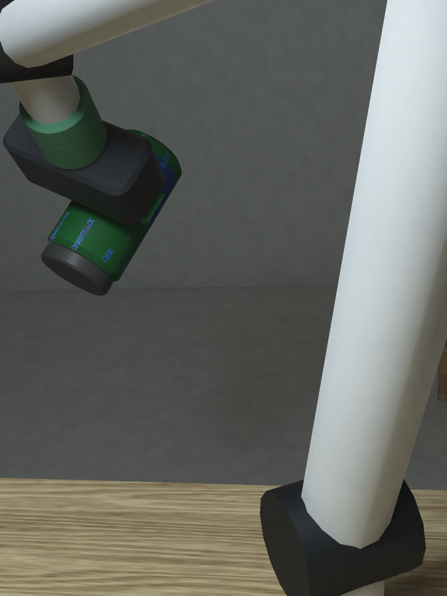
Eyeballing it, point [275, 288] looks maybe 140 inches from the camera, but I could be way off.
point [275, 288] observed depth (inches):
126.7
